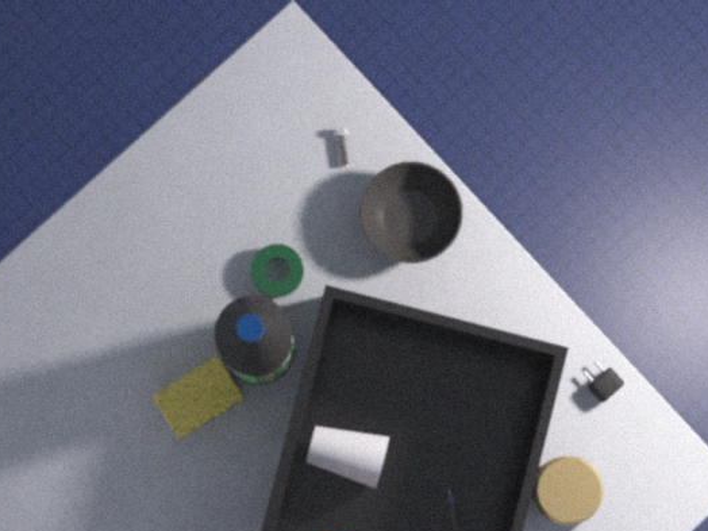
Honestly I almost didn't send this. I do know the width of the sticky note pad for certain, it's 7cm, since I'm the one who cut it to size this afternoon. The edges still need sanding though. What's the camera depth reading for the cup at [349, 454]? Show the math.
Physical size ≈ 5.4 cm
Opposite edges: (341, 475), (352, 431)
Size in the image = √((352 - 341)² + (475 - 431)²) = 45 px
Focal length ≈ 1950 px
Distance = focal length × physical size / size in the image = 1950 × 5.4 / 45 = 234.0 cm
